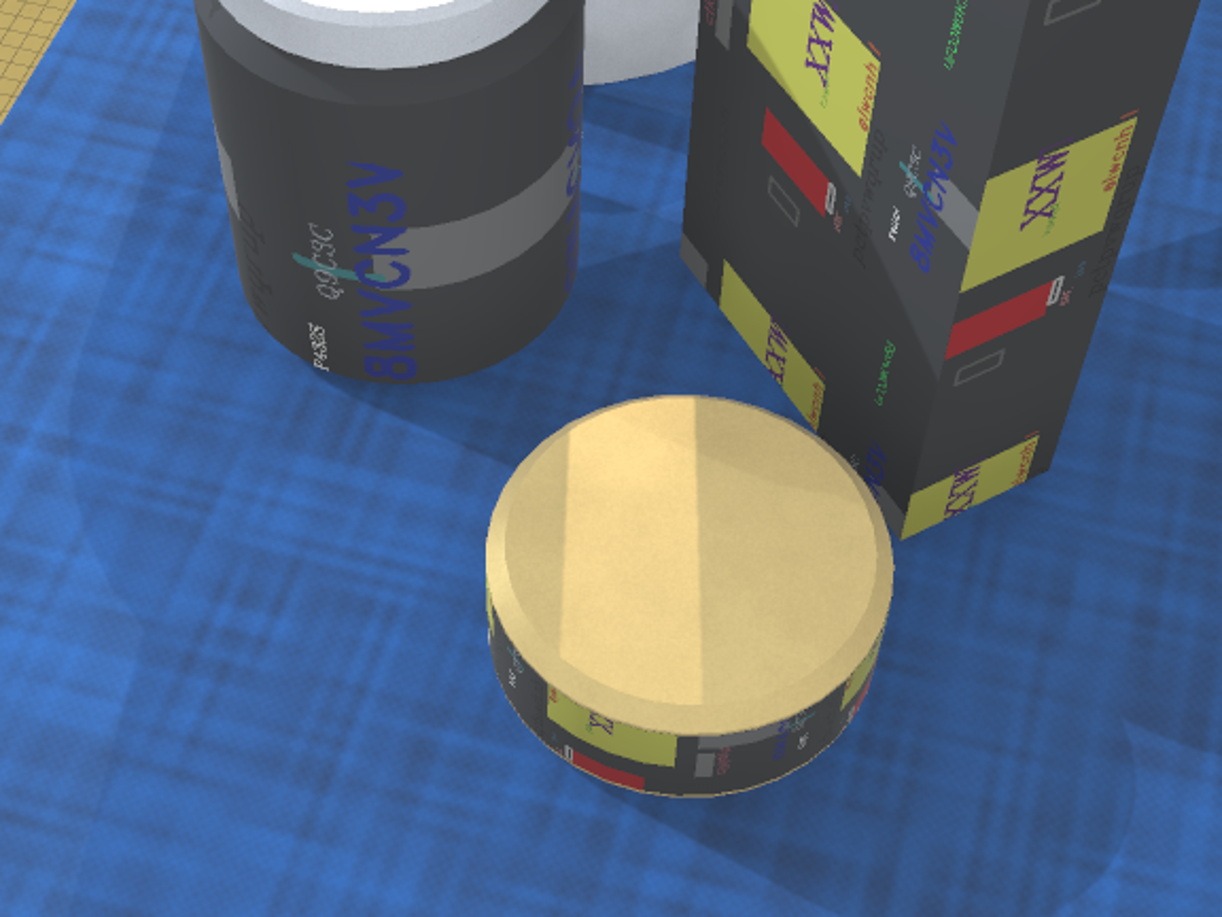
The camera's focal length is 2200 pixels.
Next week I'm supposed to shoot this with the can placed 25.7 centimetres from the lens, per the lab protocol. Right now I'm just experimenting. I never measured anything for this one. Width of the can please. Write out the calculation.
Depth ~ 45.0 cm
Edge pixels: (486, 596), (889, 596)
Size in the image = 889 - 486 = 403 px
True size = depth * size in the image / focal length = 45.0 * 403 / 2200 = 8.2 cm
